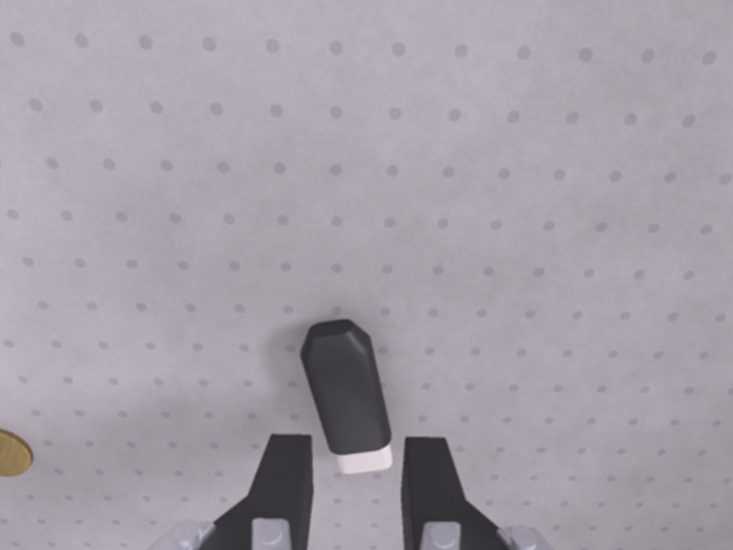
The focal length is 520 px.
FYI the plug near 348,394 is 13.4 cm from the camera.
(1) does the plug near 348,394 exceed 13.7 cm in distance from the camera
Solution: no
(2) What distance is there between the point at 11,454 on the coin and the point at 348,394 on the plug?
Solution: ~10.7 cm
